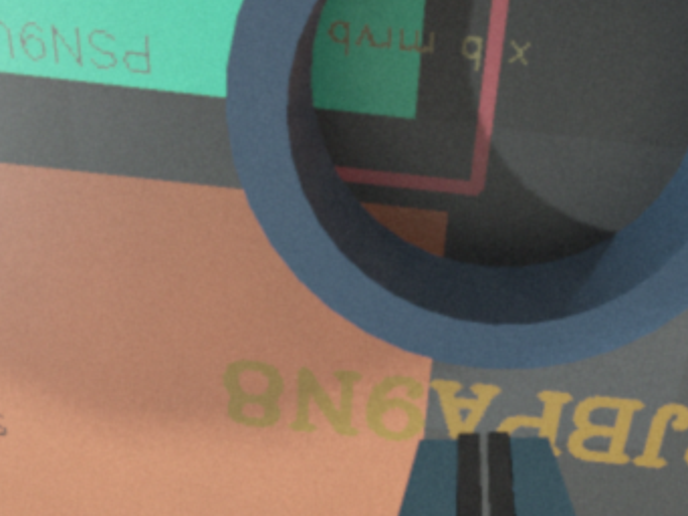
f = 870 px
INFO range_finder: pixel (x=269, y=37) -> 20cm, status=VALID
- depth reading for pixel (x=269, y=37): 20cm
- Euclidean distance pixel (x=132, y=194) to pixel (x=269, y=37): 8cm
